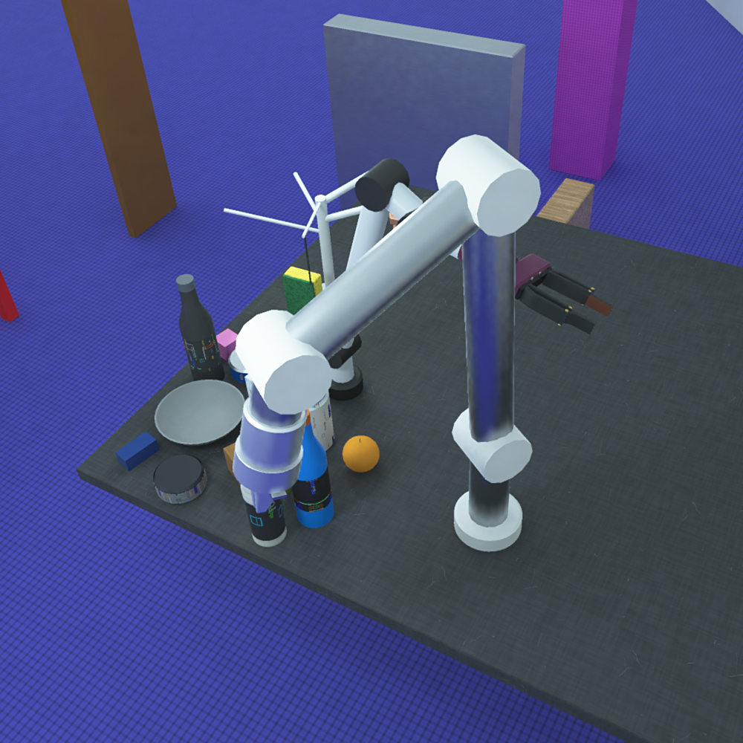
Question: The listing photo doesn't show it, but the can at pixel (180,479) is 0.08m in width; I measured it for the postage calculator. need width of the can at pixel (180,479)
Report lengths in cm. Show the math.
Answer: Physical size ≈ 8.0 cm (given)
No estimate is needed, so the answer is 8.0 cm.
